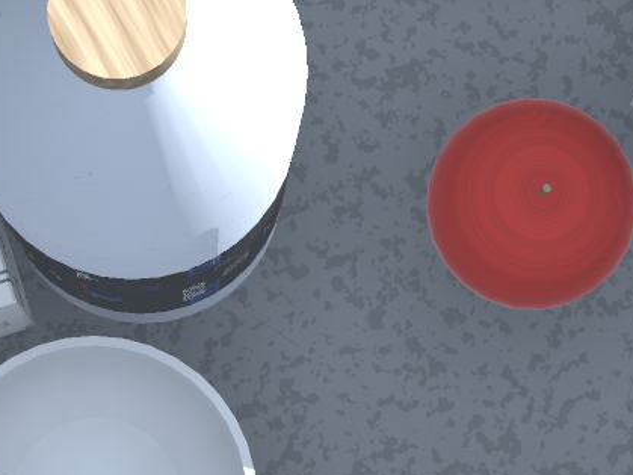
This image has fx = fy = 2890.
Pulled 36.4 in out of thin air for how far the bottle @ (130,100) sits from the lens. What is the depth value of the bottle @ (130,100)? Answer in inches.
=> 25.6
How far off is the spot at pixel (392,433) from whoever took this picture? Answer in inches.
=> 36.6
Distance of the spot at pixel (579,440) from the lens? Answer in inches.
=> 36.7
